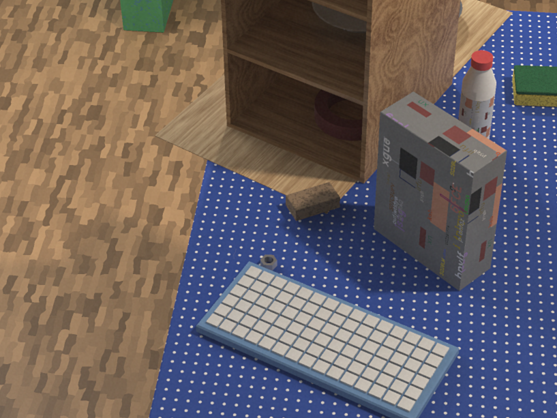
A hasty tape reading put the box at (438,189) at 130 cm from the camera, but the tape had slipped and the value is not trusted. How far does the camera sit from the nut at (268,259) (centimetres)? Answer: 178
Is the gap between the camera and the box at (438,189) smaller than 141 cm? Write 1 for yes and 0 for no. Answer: 0
